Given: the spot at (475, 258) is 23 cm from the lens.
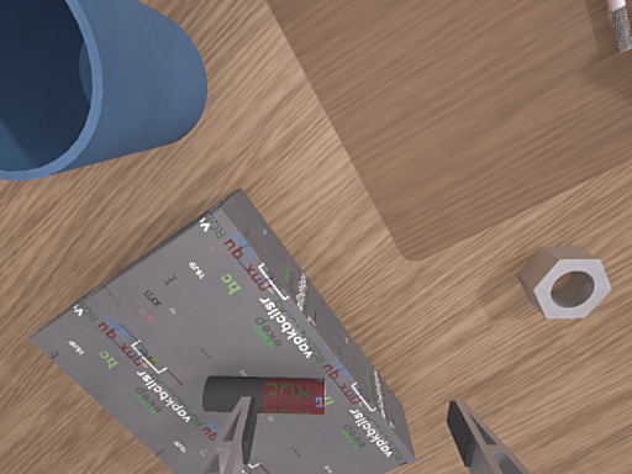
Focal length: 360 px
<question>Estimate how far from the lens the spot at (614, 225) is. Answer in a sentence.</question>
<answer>It's 22 cm away.</answer>
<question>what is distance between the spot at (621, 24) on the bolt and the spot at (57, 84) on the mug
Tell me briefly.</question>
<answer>Straight line: 28 cm.</answer>
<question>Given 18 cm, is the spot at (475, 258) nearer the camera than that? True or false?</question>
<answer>False</answer>
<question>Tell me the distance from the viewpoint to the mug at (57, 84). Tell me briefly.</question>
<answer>17.9 cm from the camera.</answer>
